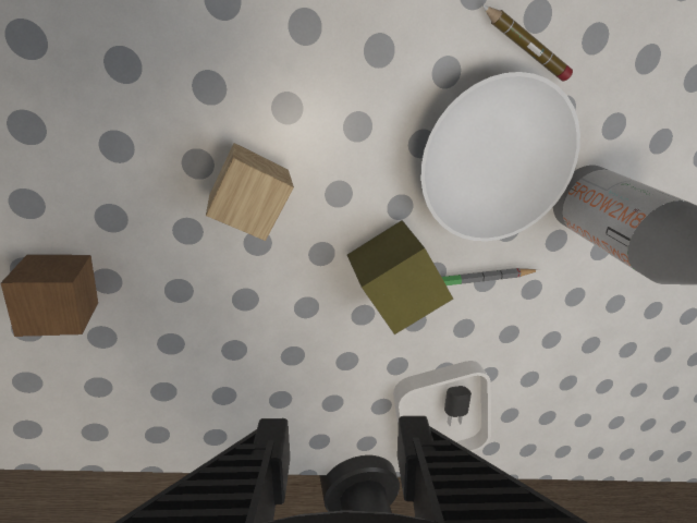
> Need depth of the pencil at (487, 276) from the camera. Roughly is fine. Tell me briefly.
Maybe 43 centimetres.
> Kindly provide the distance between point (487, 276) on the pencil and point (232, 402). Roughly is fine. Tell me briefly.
approx 28 centimetres
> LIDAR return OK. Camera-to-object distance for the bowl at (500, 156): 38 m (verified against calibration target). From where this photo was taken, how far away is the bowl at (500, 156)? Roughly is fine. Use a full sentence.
Roughly 38 centimetres. The 38 m figure must have the wrong number or unit.
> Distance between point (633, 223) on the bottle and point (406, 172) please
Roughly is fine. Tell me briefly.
Straight line: 17 centimetres.
